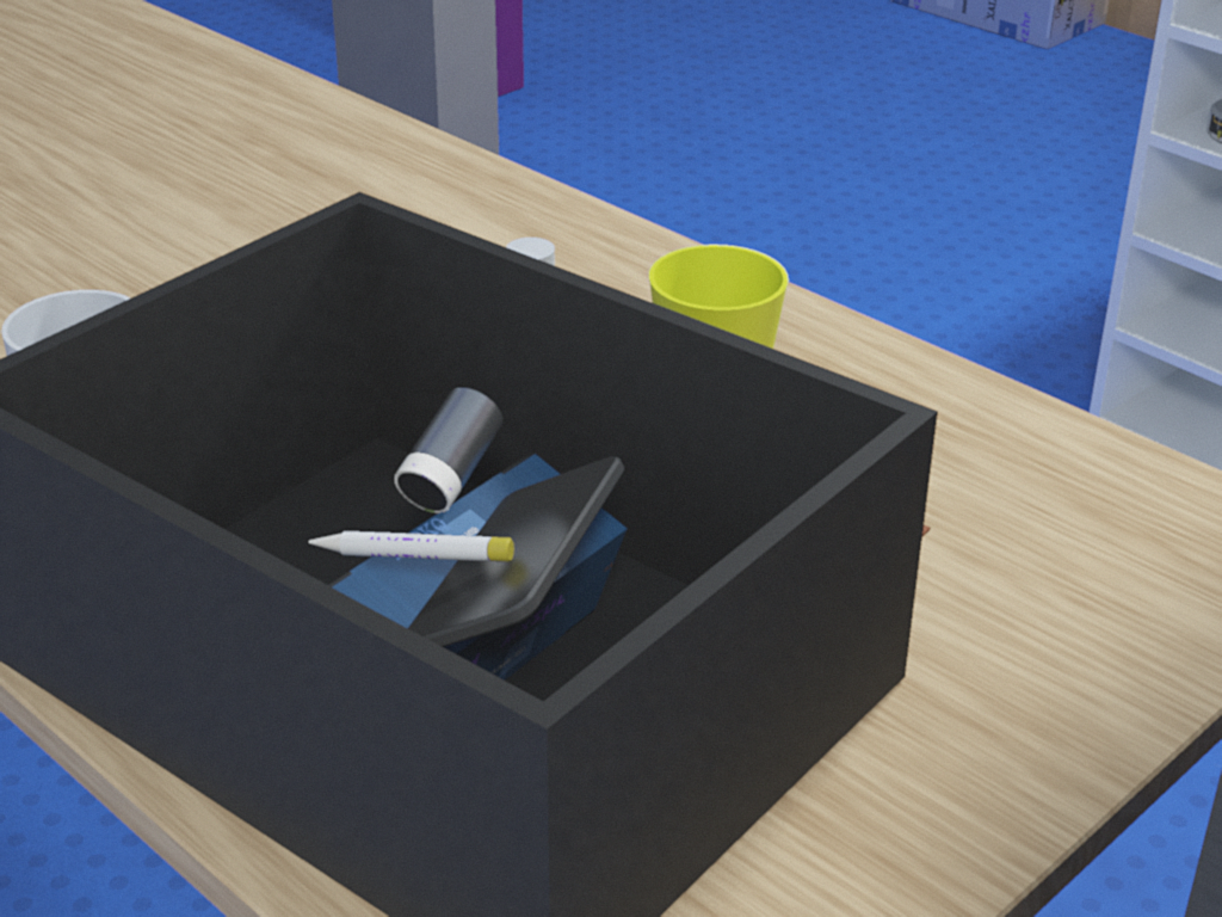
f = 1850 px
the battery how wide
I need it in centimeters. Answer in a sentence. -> My estimate is 3.2 centimeters.
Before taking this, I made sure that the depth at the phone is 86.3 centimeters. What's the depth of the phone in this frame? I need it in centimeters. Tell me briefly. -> Based on your figure, 86.3 centimeters.
